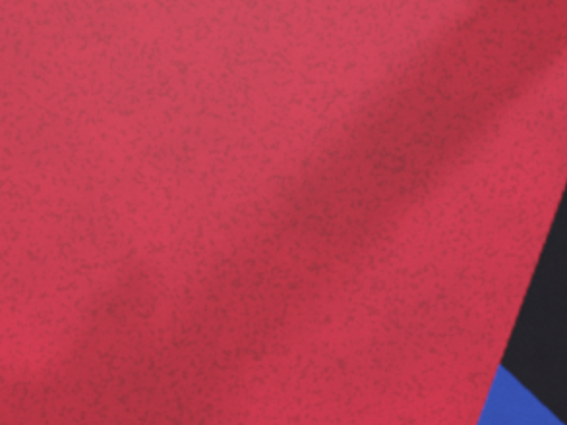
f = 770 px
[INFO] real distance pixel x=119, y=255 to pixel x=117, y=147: 48 millimeters.
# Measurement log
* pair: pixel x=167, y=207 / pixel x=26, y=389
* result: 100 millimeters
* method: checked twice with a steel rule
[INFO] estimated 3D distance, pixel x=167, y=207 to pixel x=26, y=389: 100 millimeters.
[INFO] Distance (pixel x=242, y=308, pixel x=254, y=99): 90 millimeters.
